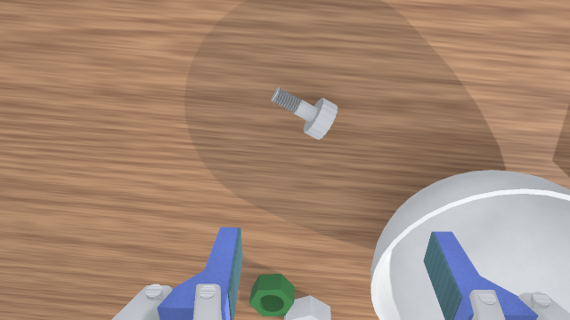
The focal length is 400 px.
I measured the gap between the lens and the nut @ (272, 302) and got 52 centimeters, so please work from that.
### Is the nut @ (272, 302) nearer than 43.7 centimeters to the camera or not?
no

